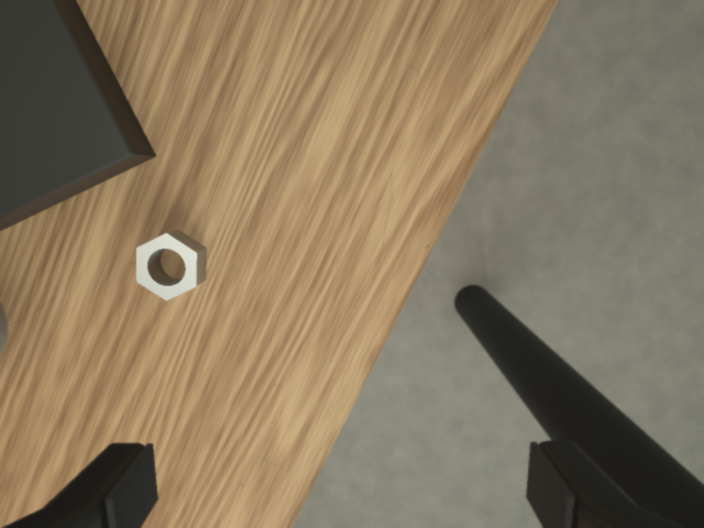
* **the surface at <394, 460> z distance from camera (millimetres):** 1219
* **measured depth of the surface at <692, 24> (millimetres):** 1003
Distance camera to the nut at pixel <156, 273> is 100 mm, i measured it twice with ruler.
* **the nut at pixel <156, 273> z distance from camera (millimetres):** 100
